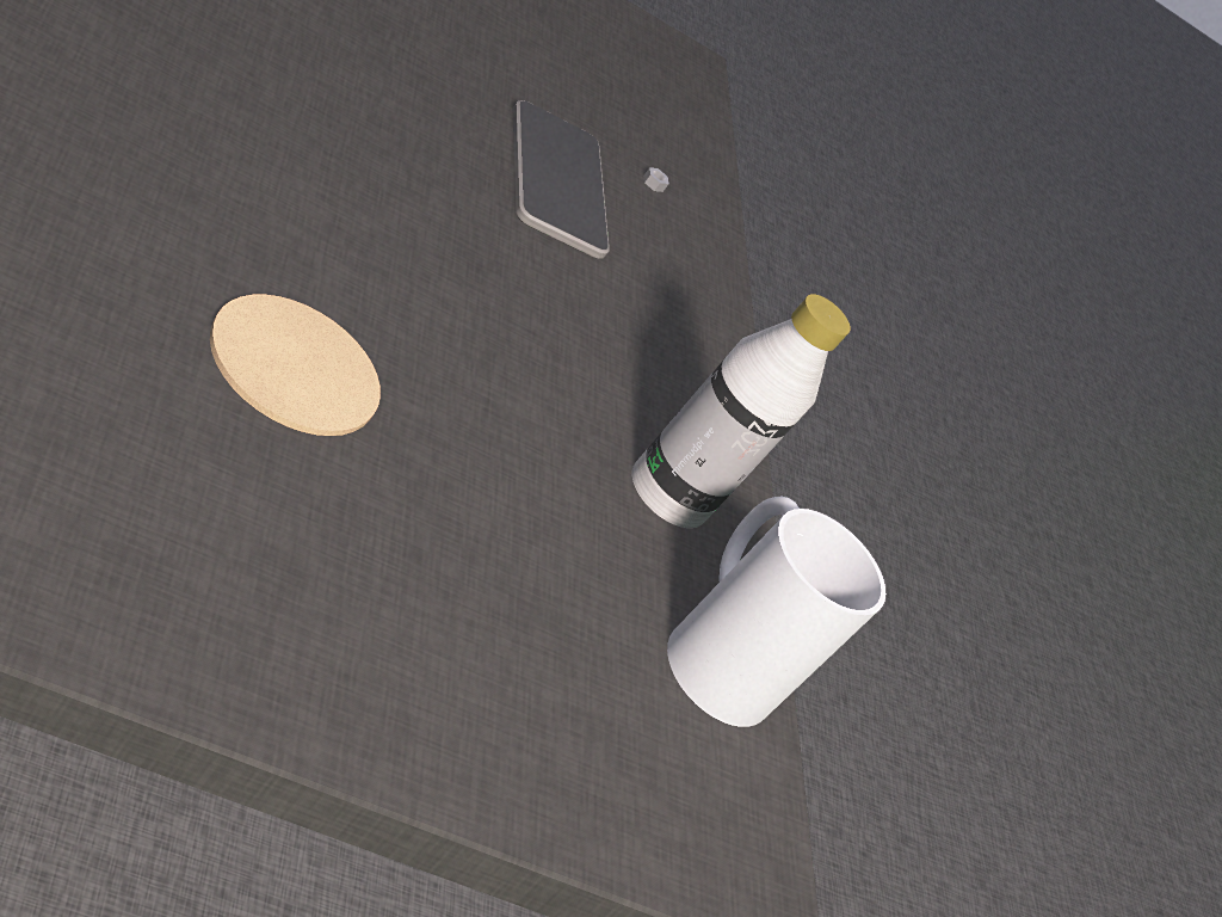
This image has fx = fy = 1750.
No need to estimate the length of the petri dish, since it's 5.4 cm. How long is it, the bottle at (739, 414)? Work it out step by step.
Depth ≈ 97.7 cm
Opposite edges: (652, 509), (835, 307)
Size in the image = √((835 − 652)² + (509 − 307)²) = 273 px
True size = depth × size in the image / focal length = 97.7 × 273 / 1750 = 15.2 cm
